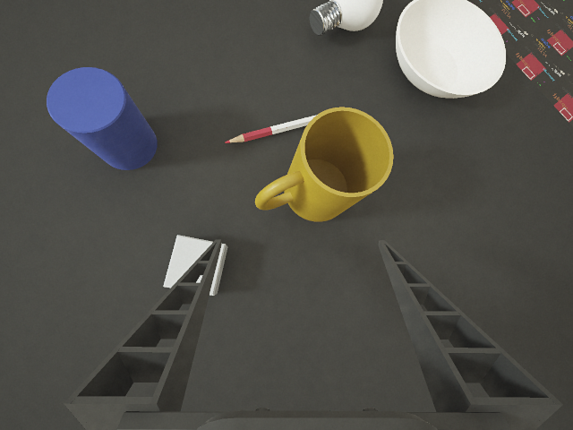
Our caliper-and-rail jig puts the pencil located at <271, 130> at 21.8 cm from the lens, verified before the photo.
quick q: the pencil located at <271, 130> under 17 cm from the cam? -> nope
